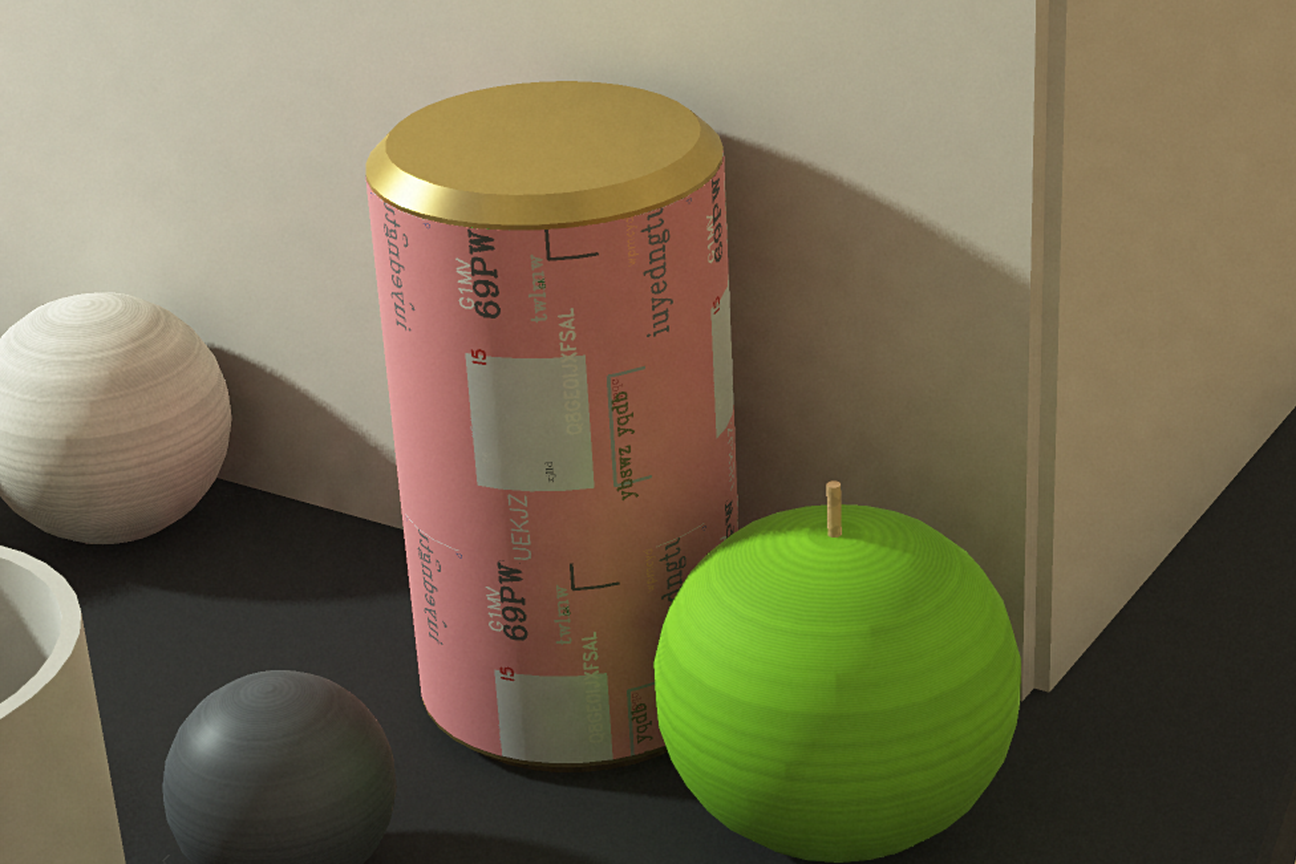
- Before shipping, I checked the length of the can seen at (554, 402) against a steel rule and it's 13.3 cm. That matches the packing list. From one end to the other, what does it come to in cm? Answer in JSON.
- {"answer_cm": 13.3}
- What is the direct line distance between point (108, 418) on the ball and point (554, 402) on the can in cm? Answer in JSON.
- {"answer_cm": 14.1}
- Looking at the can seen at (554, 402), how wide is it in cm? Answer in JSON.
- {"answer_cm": 6.4}
